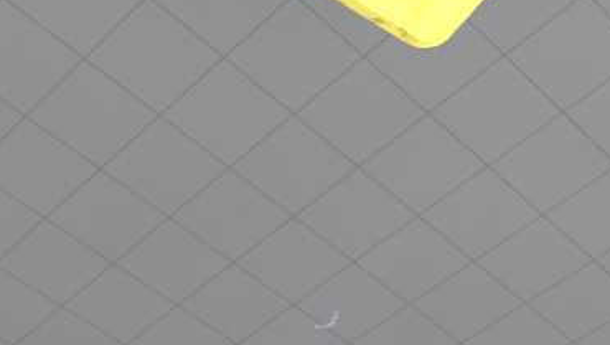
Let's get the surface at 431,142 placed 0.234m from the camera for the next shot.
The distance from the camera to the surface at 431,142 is 0.159m.
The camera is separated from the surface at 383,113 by 0.155m.
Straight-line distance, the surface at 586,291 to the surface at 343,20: 0.072m.
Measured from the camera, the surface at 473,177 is 0.163m away.
